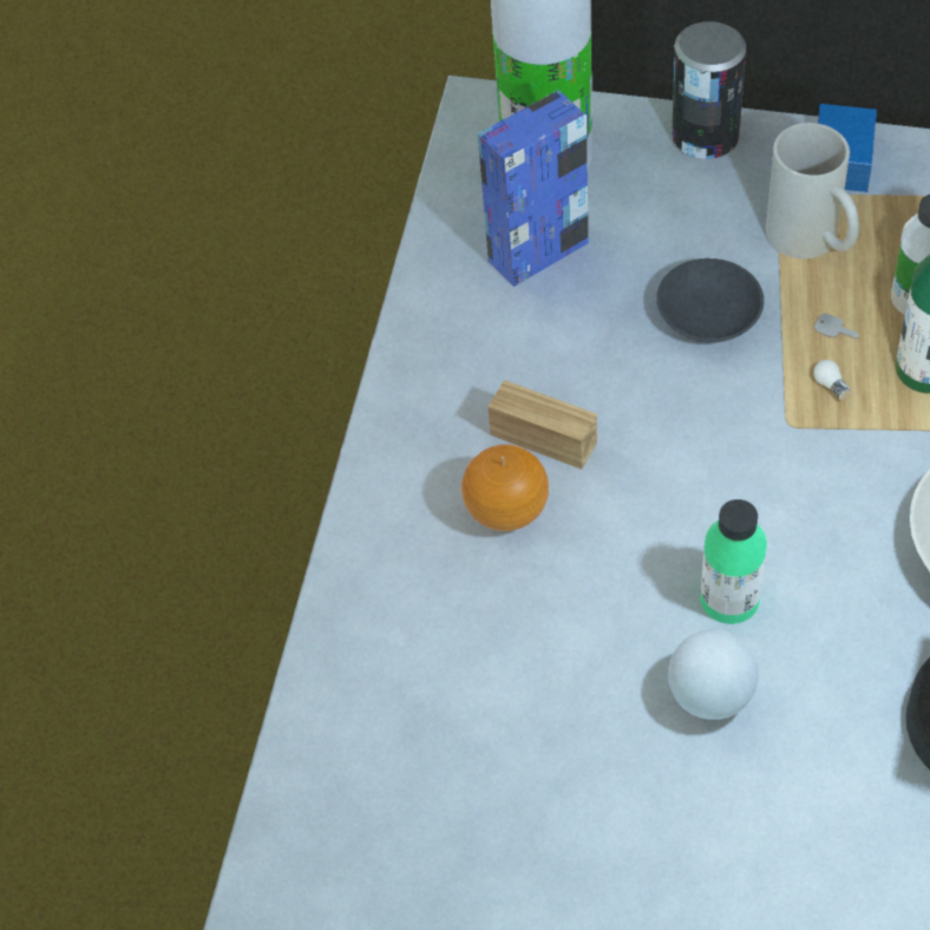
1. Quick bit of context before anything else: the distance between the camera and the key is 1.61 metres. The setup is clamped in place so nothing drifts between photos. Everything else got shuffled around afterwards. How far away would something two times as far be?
3.22 metres
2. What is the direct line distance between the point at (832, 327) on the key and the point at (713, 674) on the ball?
approximately 0.39 metres
